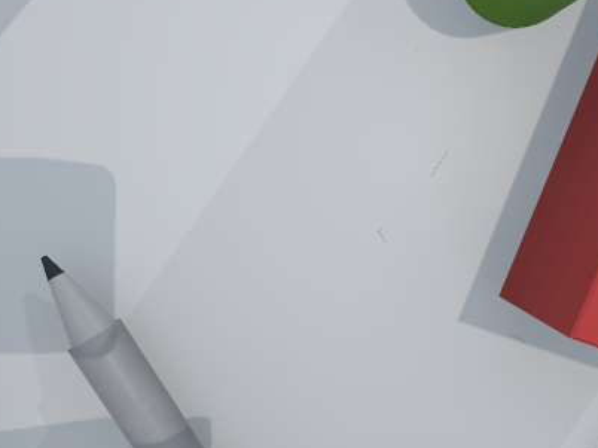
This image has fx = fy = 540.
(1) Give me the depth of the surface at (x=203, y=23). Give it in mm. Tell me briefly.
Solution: Close to 139 millimetres.
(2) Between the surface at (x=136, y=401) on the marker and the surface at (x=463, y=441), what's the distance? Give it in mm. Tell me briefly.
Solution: I'd say 90 millimetres.
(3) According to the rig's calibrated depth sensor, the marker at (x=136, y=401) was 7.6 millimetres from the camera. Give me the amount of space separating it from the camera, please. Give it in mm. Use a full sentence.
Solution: About 132 millimetres, going by the photo. Is 7.6 millimetres a typo?
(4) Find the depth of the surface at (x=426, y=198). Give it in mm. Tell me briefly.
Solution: 142 millimetres or so.
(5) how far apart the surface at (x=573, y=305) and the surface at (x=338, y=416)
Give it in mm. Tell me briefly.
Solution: About 70 millimetres, straight-line.
